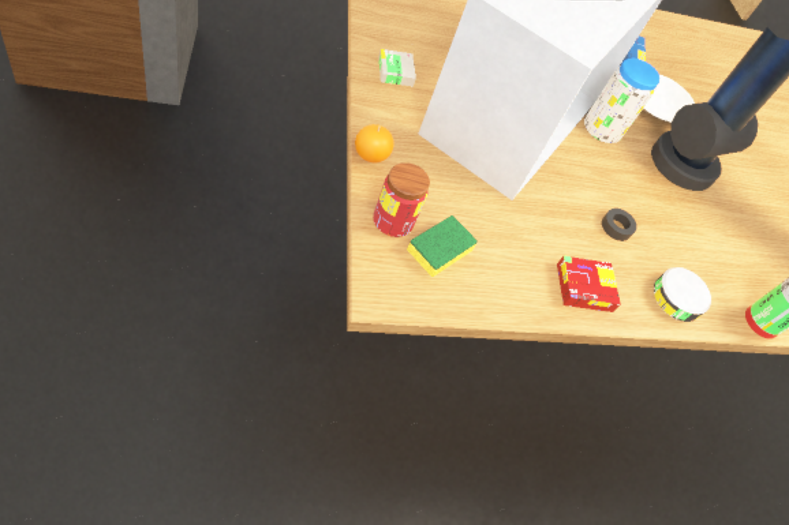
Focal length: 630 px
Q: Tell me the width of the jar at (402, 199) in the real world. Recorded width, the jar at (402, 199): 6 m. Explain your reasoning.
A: 6 m can't be right, so I'll go by the picture.
Distance ~ 90.1 cm
Opposite edges: (381, 193), (422, 206)
Size in pixels = sqrt((422 - 381)**2 + (206 - 193)**2) = 43 px
Actual size = distance * size in pixels / focal length = 90.1 * 43 / 630 = 6.1 cm
